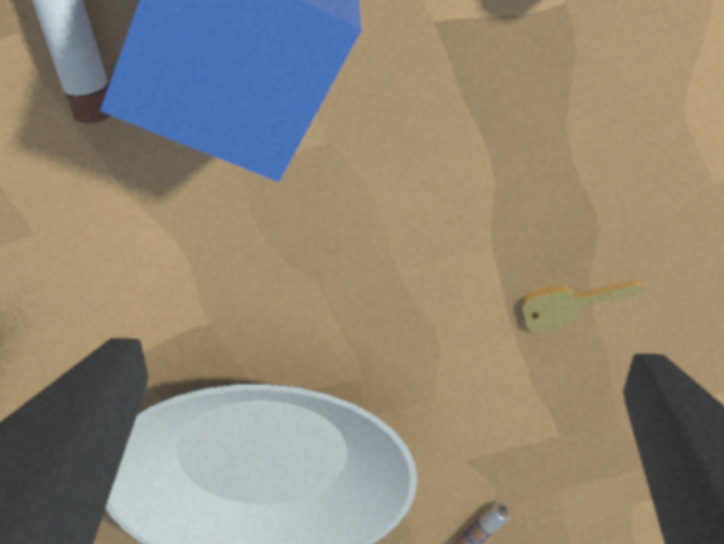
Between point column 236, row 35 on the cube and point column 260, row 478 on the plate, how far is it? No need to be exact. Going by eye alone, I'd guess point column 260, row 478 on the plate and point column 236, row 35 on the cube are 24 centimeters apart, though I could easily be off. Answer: 25 centimeters or so.
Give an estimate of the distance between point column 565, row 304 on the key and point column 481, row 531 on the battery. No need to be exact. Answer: roughly 16 centimeters
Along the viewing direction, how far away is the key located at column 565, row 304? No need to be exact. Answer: Looks like 30 centimeters.
